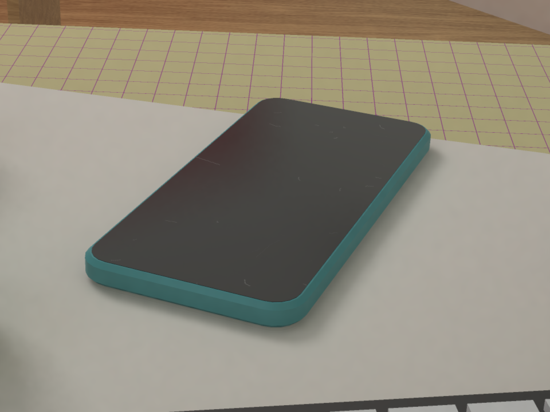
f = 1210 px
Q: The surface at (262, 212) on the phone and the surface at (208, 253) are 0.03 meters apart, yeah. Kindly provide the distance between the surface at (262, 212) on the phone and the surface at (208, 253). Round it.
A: Measured point to point, the surface at (262, 212) on the phone and the surface at (208, 253) are 0.03 meters apart.
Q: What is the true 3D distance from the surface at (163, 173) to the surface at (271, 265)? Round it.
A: Straight-line distance, the surface at (163, 173) to the surface at (271, 265): 0.08 meters.
